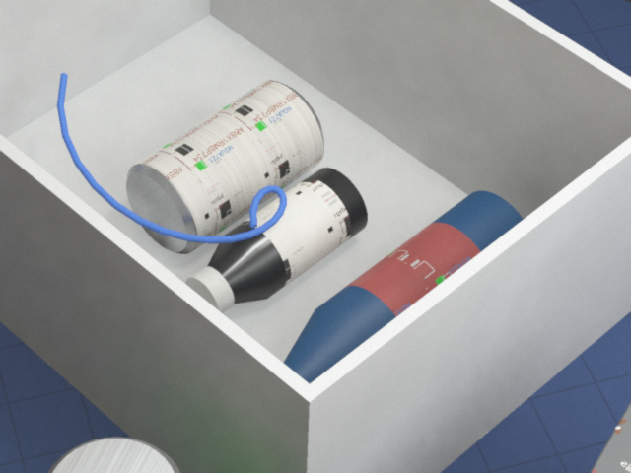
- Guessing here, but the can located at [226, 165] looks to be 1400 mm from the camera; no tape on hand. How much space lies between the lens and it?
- 1145 mm
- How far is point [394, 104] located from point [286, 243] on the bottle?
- 154 mm
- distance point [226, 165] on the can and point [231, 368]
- 244 mm
